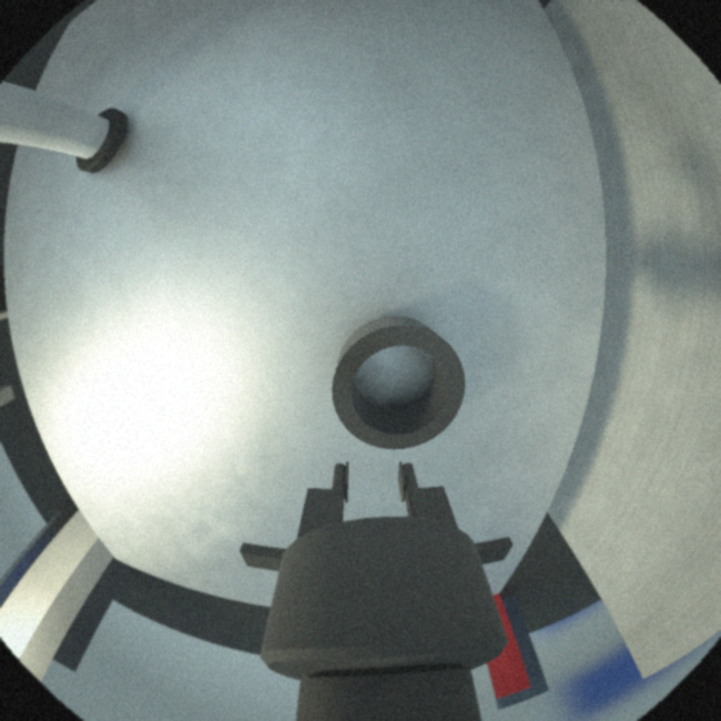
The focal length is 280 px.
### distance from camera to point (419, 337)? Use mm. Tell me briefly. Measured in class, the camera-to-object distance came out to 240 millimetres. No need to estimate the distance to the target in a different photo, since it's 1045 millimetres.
Depth: 240 millimetres.

